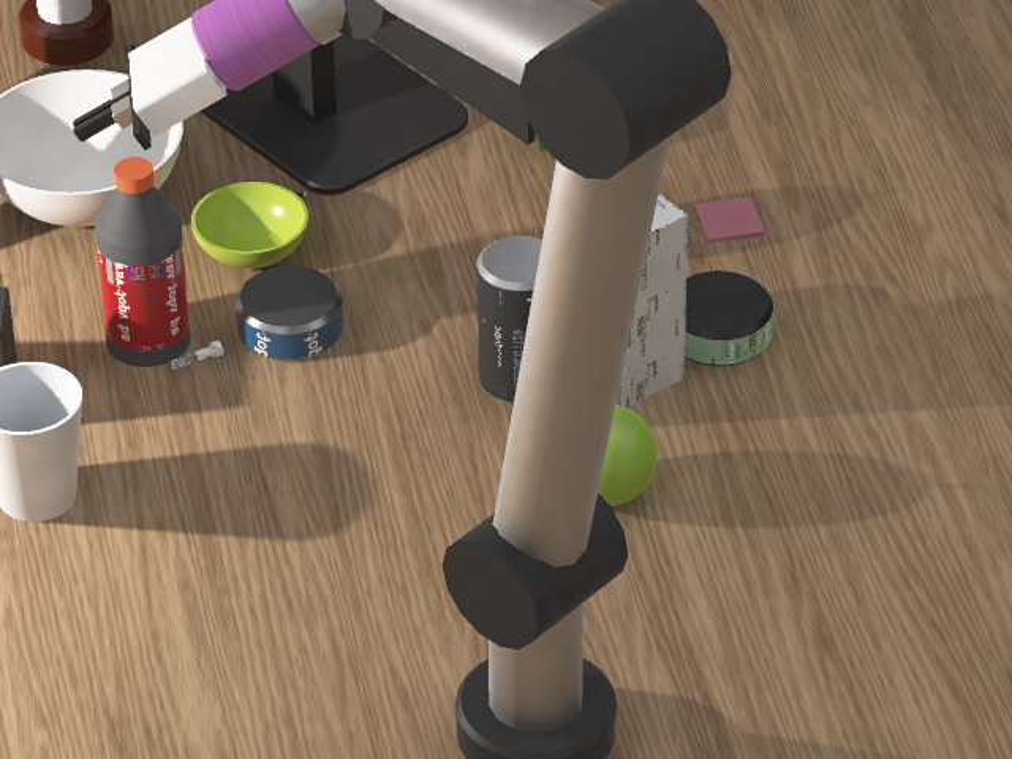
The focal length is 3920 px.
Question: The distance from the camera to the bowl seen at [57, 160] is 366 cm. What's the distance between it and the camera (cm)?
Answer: 366 cm

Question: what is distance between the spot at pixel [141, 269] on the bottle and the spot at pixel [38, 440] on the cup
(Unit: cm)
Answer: 22 cm

